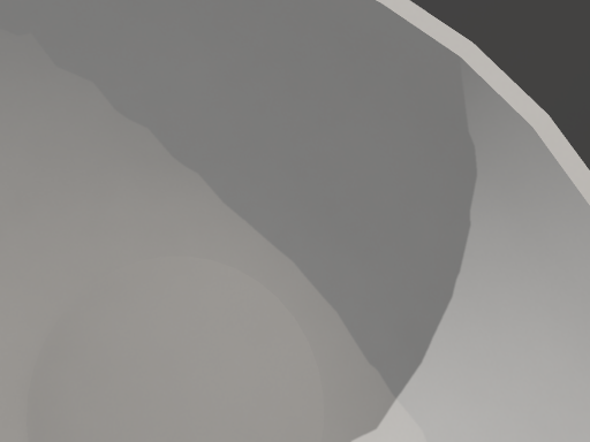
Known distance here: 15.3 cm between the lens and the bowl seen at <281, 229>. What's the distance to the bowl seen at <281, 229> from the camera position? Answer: 15.3 cm
